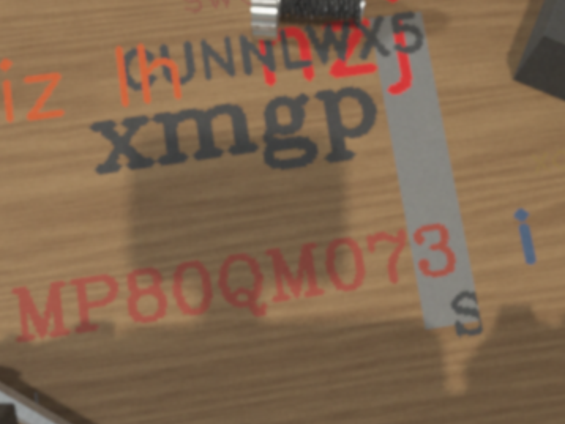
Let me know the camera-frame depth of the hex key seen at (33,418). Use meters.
It's 0.184m away.
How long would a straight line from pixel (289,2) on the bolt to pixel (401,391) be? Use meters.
~0.099m
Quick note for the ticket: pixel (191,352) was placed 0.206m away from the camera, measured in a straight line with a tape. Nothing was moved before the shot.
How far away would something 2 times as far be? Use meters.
That comes to 0.412m.
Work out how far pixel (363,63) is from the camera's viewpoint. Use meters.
Depth: 0.222m.
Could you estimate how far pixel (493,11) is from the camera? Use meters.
That's 0.224m.
